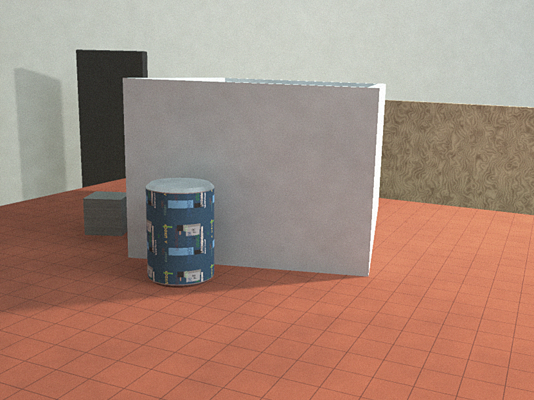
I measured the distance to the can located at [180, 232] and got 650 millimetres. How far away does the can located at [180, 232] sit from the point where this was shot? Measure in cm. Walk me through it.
Distance ≈ 65.0 cm (from the question)
So the depth is 65.0 cm.
